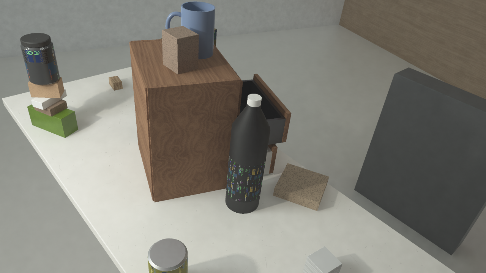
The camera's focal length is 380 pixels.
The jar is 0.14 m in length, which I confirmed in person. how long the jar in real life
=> The stated value is 0.14 m.
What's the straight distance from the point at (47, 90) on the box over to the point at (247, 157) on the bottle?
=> Straight line: 0.64 m.
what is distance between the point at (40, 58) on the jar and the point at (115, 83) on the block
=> Straight line: 0.376 m.
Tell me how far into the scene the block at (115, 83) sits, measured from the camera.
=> Depth: 1.39 m.
